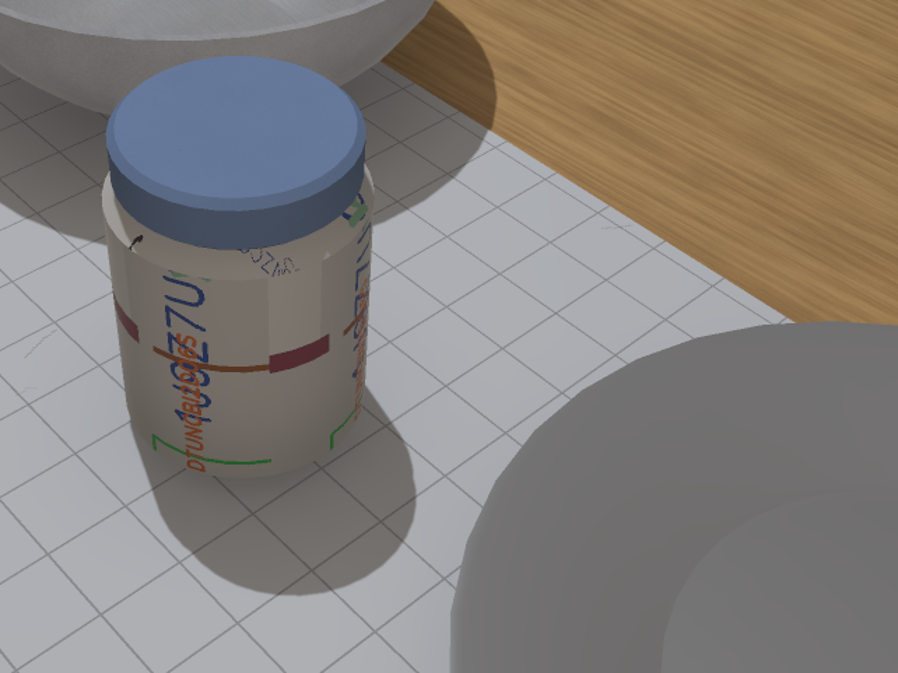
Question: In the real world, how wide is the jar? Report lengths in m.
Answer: 0.063

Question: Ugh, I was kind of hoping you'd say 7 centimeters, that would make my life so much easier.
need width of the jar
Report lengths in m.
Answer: 0.063

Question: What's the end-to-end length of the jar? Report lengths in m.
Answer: 0.107

